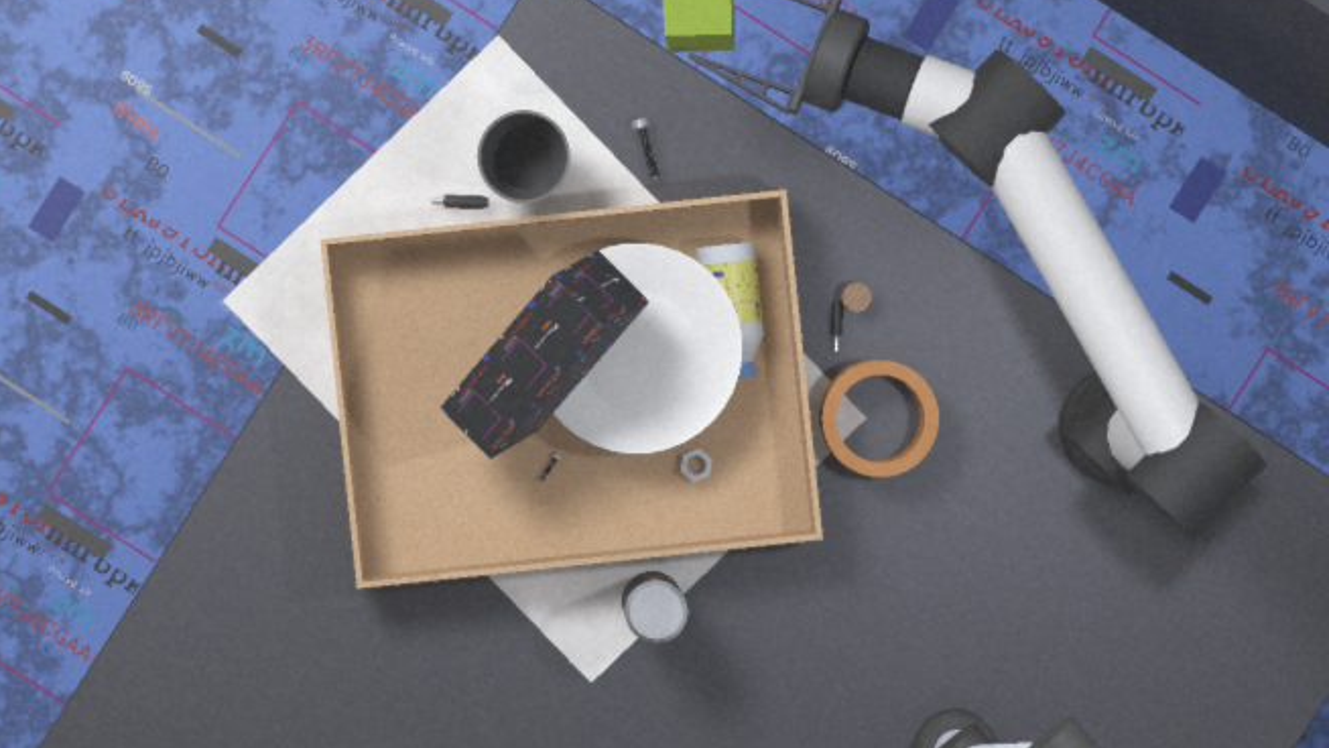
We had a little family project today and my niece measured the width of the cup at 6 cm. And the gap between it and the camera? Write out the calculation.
Physical size = 6.0 cm (as stated)
Edges: (478, 156), (570, 156)
Apparent size = 570 - 478 = 92 px
Focal length ≈ 4610 px
Depth = focal length * physical size / apparent size = 4610 * 6.0 / 92 = 300.7 cm
